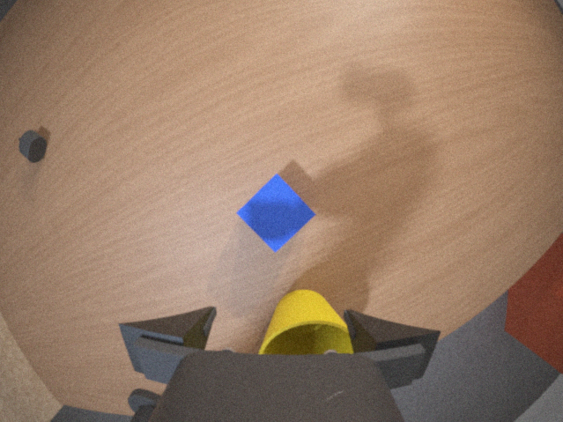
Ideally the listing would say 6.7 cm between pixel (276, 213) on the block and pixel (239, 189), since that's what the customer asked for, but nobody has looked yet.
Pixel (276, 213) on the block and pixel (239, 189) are 6.2 cm apart.
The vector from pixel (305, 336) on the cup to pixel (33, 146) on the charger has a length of 44.2 cm.
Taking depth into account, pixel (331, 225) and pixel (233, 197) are 10.4 cm apart.
